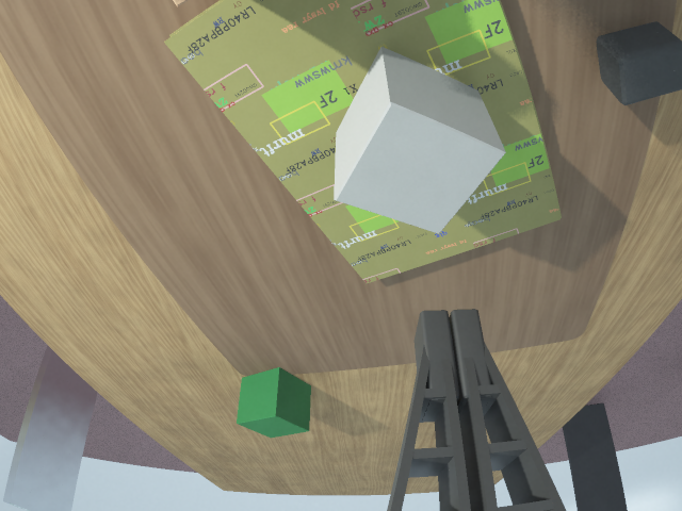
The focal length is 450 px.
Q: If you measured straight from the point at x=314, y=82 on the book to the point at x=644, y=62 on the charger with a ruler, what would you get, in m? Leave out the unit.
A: 0.159
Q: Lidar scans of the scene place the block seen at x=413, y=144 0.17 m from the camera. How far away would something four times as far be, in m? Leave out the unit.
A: 0.68
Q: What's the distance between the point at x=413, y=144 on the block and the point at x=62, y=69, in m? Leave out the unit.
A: 0.193
